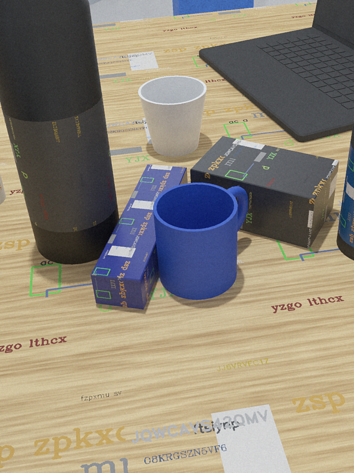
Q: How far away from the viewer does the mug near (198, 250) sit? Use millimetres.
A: 502 mm
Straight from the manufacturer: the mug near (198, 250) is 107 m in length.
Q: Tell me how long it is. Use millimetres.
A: Roughly 107 mm. The 107 m figure must have the wrong number or unit.
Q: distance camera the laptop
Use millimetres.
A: 887 mm
